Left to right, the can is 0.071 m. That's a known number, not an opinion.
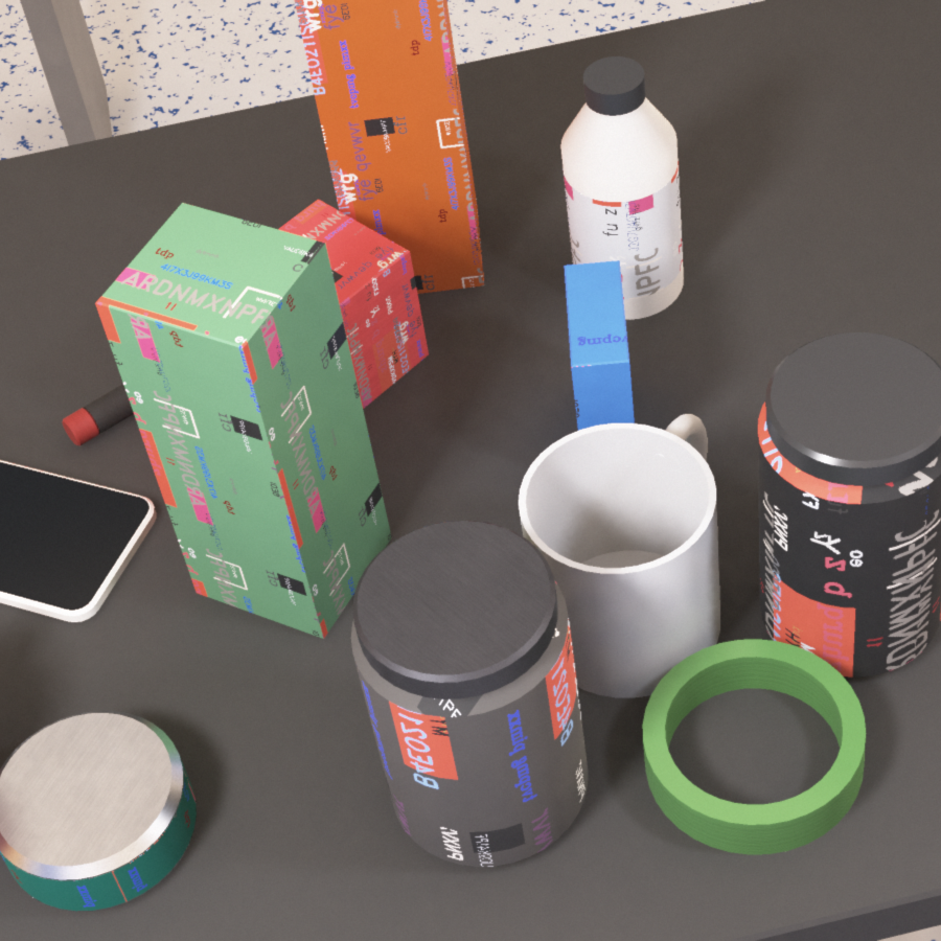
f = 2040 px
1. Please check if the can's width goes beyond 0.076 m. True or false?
False.
